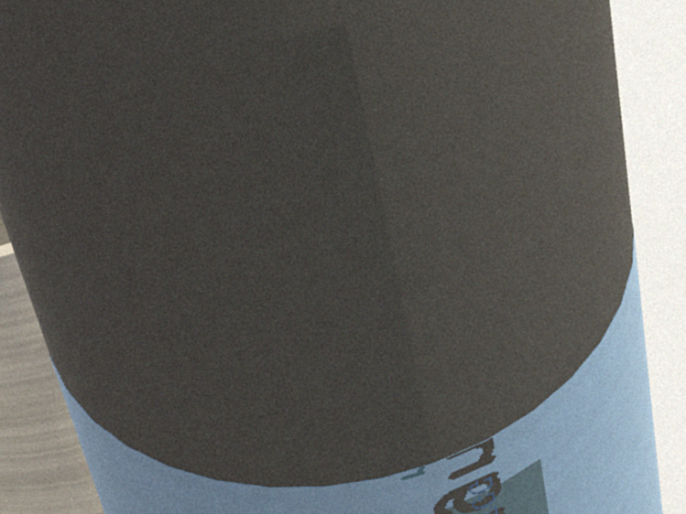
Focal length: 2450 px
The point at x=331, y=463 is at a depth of 327 millimeters.
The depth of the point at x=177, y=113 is 285 millimeters.
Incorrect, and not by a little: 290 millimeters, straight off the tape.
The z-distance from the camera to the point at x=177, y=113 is 290 millimeters.
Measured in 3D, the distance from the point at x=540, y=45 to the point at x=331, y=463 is 67 millimeters.
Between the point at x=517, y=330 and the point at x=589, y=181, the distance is 22 millimeters.
